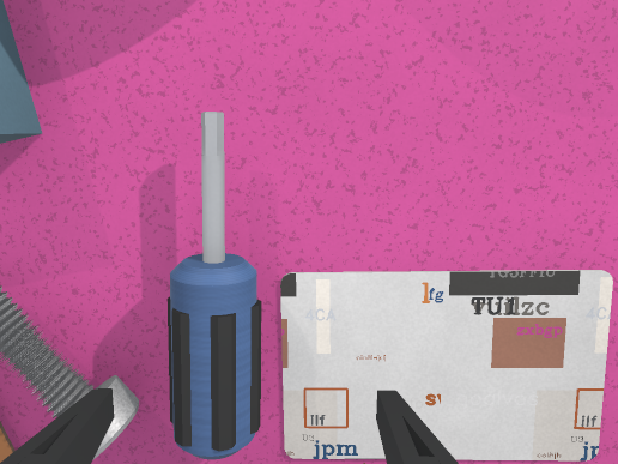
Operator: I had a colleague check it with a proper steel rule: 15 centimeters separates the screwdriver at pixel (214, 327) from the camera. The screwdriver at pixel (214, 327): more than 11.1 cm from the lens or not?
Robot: yes
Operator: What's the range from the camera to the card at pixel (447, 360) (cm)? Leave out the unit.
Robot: 18.3
